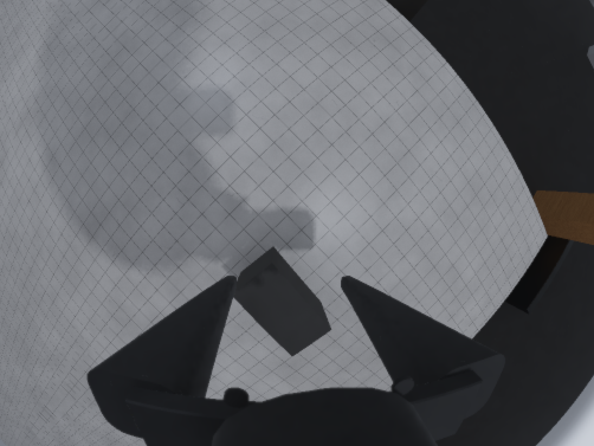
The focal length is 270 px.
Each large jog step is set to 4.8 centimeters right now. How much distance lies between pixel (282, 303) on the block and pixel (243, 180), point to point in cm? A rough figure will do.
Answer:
10 centimeters
